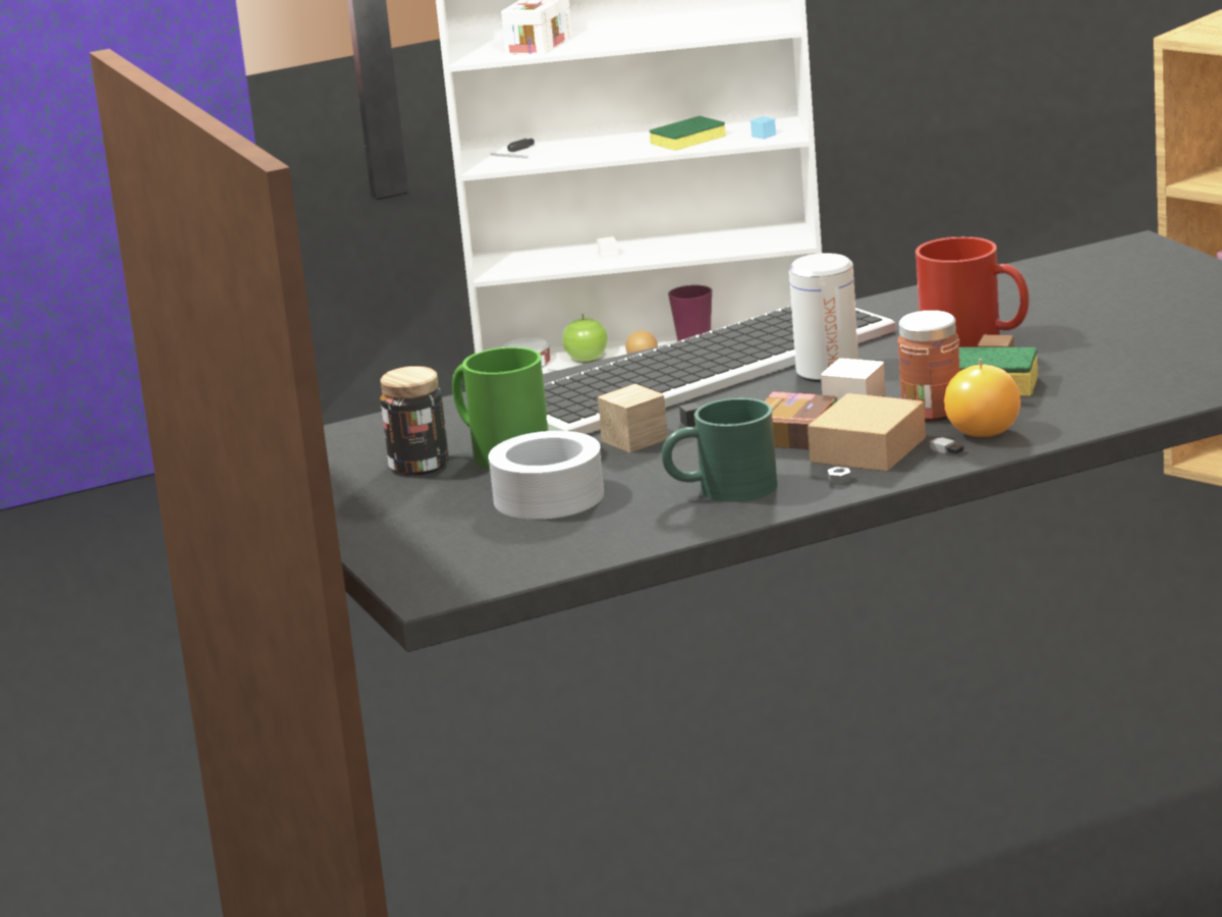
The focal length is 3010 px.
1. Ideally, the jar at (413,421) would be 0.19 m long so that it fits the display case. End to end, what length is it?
0.11 m
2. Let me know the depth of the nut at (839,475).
2.88 m
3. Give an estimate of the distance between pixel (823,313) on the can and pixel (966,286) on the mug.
0.16 m
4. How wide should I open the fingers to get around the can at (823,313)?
0.07 m
